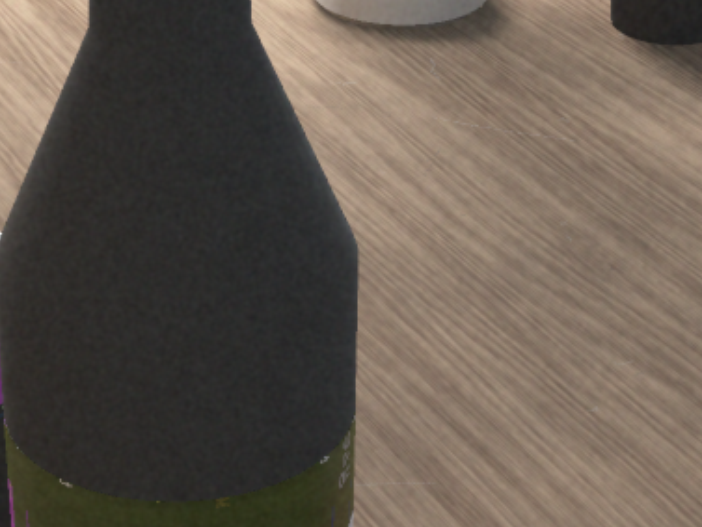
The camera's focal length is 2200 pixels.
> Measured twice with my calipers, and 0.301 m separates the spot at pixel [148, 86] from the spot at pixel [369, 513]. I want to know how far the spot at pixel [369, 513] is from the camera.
~0.694 m
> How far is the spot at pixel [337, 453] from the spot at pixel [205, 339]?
~0.051 m
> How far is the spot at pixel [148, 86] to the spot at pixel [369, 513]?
0.301 m
